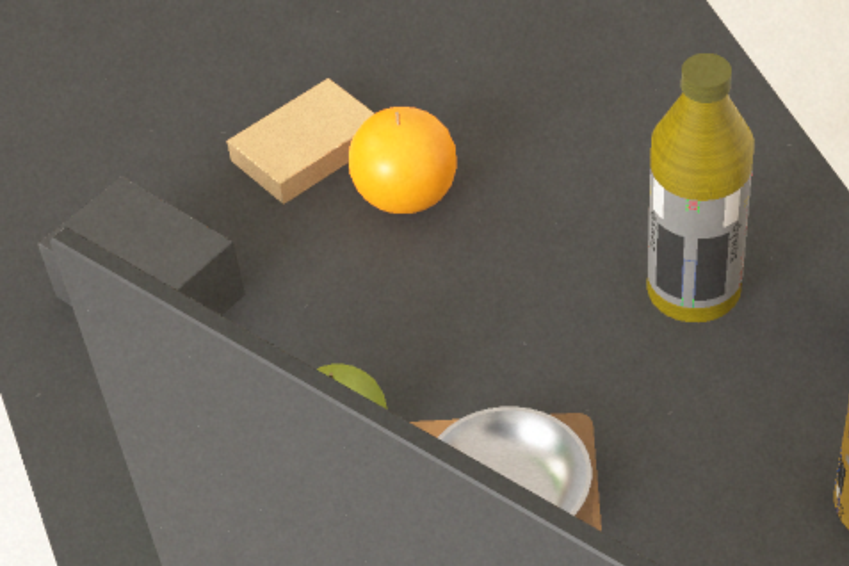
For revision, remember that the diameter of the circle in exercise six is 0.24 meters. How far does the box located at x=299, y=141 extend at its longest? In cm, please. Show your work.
Distance: about 134.6 cm
Endpoints: (249, 175), (363, 105)
Span in the image = sqrt((363 - 249)^2 + (175 - 105)^2) = 134 px
Focal length: about 1870 px
Physical span = distance * span in the image / focal length = 134.6 * 134 / 1870 = 9.6 cm
